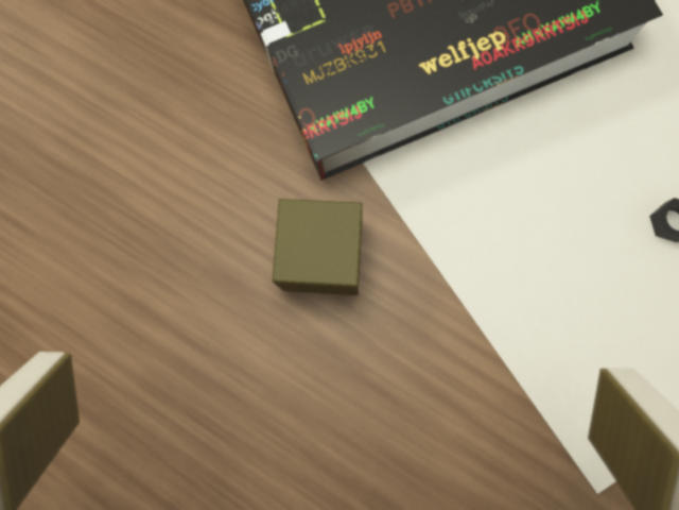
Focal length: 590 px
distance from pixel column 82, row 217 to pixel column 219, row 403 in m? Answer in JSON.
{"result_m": 0.088}
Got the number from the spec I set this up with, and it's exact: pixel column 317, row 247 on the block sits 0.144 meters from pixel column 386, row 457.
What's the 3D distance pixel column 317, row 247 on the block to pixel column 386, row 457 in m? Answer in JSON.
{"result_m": 0.144}
